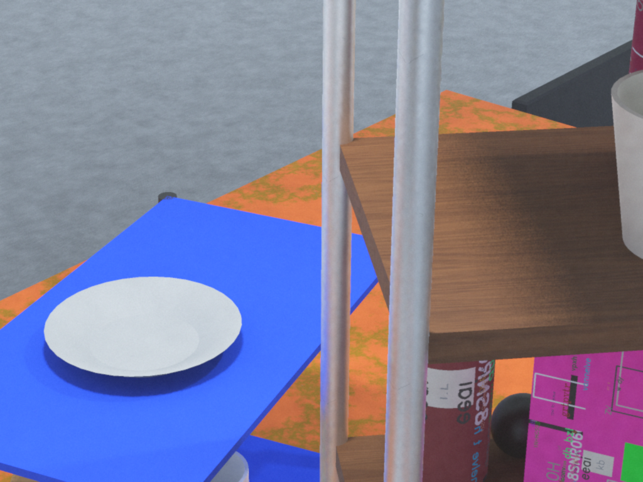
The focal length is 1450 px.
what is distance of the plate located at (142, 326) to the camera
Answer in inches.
I'd say 42.4 inches.
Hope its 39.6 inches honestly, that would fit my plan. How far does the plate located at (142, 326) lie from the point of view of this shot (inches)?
42.4 inches, roughly.
